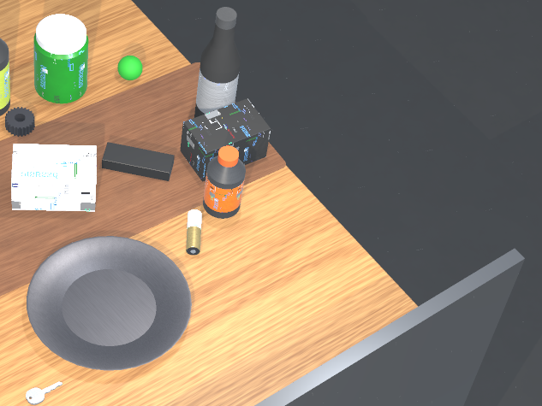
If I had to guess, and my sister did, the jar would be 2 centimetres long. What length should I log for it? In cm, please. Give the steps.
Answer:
Distance: about 230.2 cm
Edges: (60, 14), (60, 102)
Apparent span = 102 - 14 = 88 px
Focal length: about 1500 px
Real span = distance * apparent span / focal length = 230.2 * 88 / 1500 = 13.5 cm
